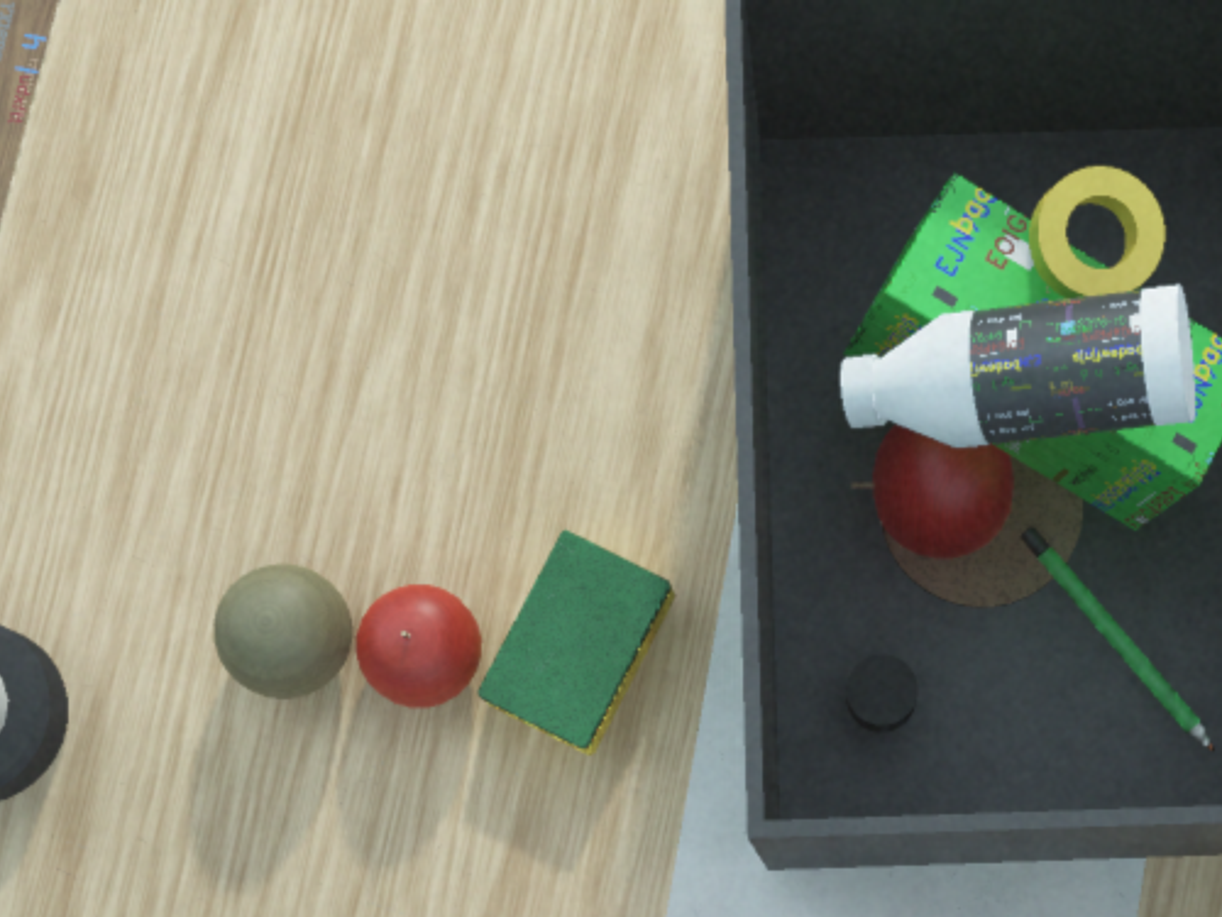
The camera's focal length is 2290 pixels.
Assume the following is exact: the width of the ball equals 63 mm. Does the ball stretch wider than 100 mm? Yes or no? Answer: no
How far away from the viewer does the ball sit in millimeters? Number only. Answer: 1076
